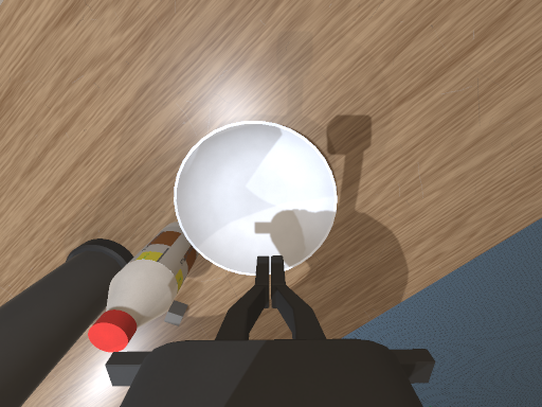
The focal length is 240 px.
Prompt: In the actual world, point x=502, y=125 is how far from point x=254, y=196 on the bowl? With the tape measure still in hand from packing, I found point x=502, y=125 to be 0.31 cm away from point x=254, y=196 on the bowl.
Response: It looks closer to 0.308 m, so I'd double-check that 0.31 cm.

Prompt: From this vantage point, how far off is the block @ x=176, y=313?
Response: Approx. 0.343 m

